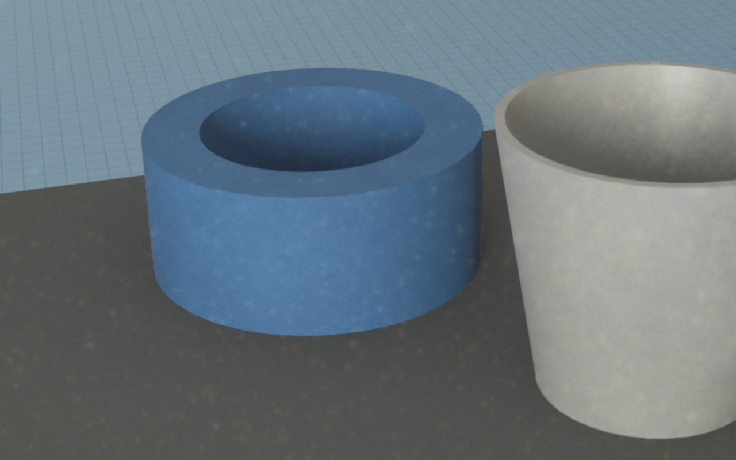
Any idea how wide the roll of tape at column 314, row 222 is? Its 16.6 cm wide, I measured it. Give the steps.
Real size = 16.6 cm (your figure)
So the width is 16.6 cm.
